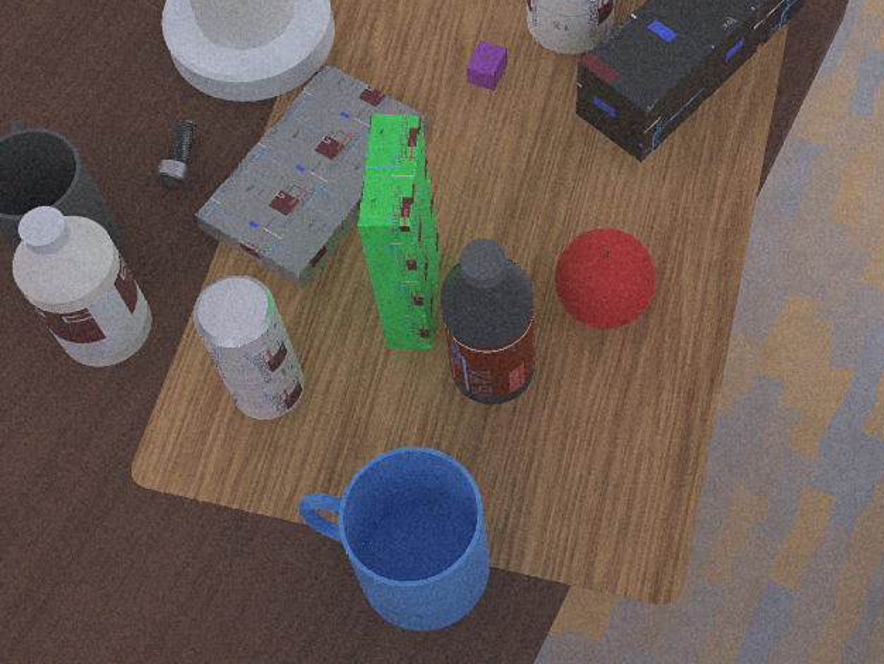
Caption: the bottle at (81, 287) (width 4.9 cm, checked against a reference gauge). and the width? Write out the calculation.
Real size: about 4.9 cm, as given
So the width is 4.9 cm.
